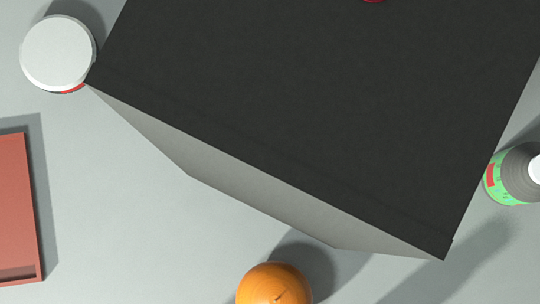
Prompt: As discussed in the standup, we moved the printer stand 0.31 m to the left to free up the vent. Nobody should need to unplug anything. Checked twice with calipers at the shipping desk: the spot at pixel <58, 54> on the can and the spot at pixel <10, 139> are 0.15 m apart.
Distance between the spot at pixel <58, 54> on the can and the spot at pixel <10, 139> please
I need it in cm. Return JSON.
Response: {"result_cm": 15}

